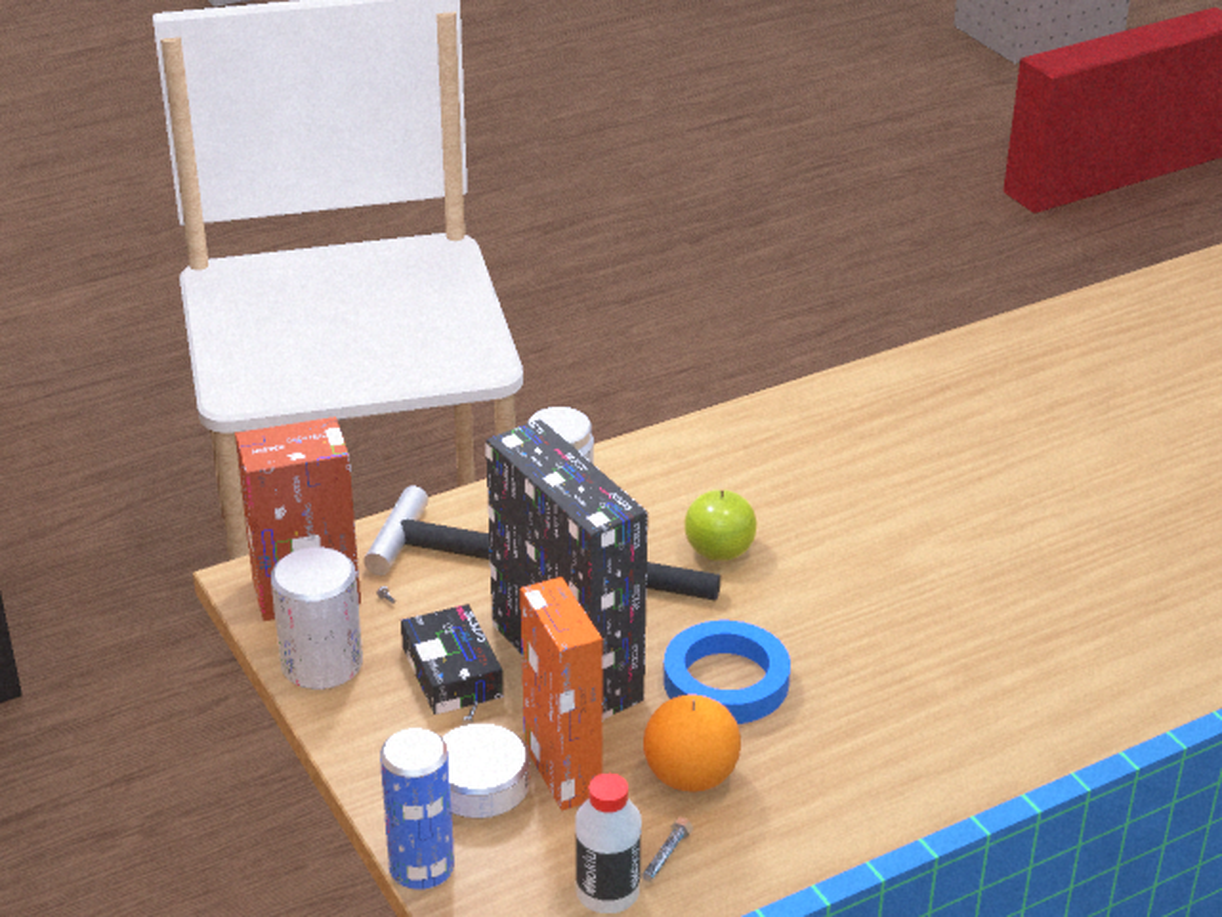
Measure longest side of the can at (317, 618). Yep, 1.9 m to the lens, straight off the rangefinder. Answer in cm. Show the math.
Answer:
Distance from the camera ≈ 190.0 cm (as stated)
Endpoints: (311, 548), (322, 689)
Size in the image = sqrt((322 - 311)^2 + (689 - 548)^2) = 141 px
Focal length ≈ 2140 px
Physical size = distance from the camera * size in the image / focal length = 190.0 * 141 / 2140 = 12.5 cm
